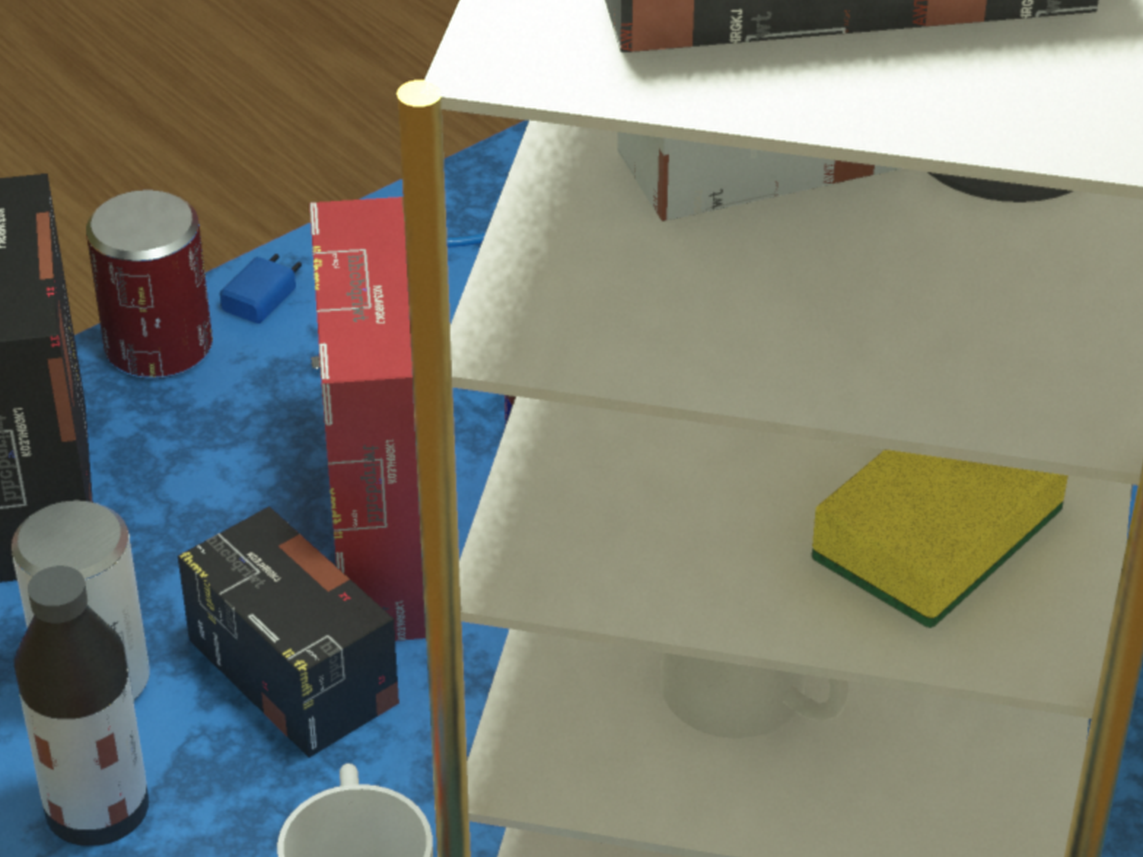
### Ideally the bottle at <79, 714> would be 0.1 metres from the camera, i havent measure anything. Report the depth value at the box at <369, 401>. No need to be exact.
1.5 metres

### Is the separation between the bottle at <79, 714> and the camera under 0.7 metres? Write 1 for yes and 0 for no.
0

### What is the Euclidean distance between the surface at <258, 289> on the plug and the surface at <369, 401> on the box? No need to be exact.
0.4 metres

